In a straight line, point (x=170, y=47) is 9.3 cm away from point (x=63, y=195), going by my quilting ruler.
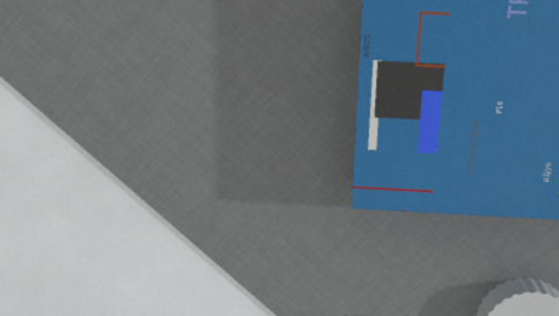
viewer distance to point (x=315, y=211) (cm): 30.2
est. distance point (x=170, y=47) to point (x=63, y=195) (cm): 9.3
